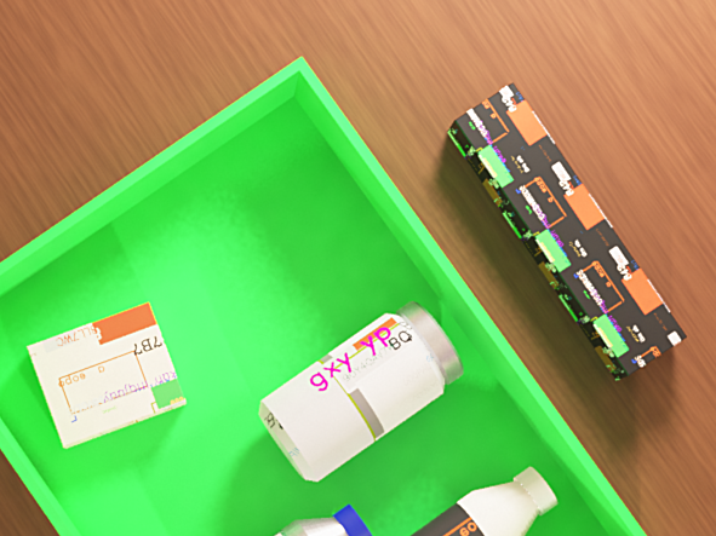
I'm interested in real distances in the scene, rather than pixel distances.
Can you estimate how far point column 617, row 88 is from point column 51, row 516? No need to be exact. Approx. 0.48 metres.
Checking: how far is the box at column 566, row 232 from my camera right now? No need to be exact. Approx. 1.23 metres.
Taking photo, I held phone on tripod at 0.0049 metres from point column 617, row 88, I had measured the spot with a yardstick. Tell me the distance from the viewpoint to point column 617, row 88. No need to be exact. Roughly 1.28 metres. The 0.0049 metres figure must have the wrong number or unit.
